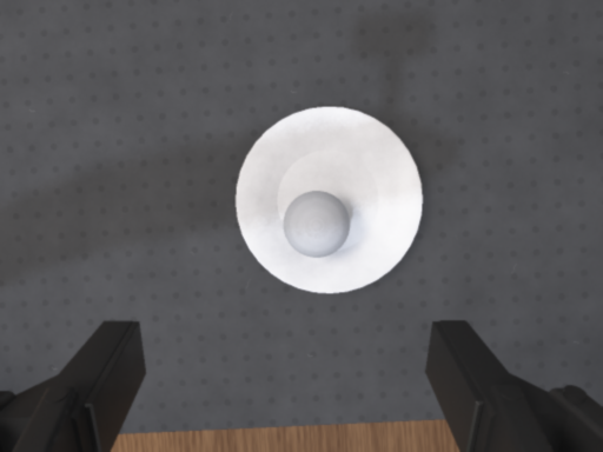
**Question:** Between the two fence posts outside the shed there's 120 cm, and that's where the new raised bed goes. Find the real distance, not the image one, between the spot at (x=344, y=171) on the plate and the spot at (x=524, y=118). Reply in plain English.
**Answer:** Roughly 19.9 cm.

